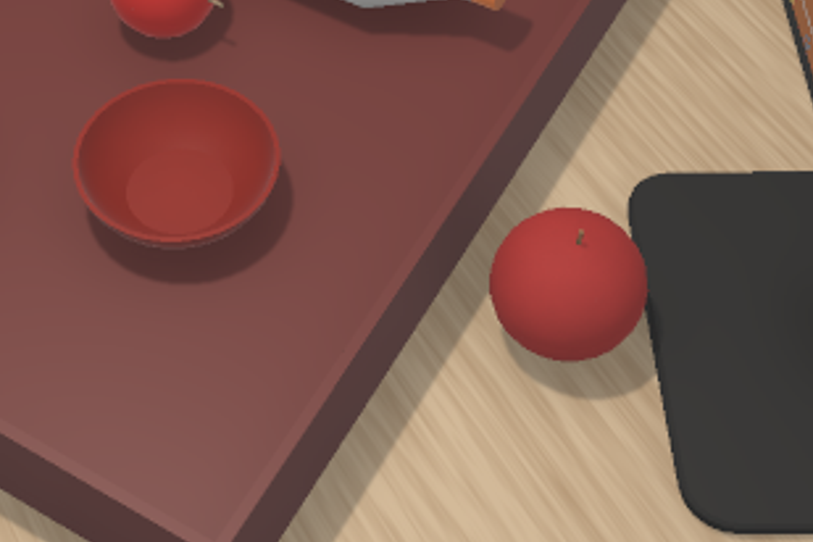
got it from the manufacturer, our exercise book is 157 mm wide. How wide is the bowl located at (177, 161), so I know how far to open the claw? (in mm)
115 mm
